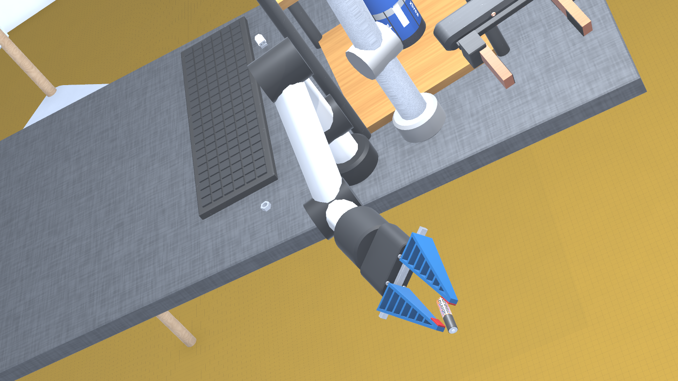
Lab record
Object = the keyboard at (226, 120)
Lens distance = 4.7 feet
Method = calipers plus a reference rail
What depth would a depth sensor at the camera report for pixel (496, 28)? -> 4.1 feet
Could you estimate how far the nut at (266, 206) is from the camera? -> 4.3 feet
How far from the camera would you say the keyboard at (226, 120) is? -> 4.7 feet
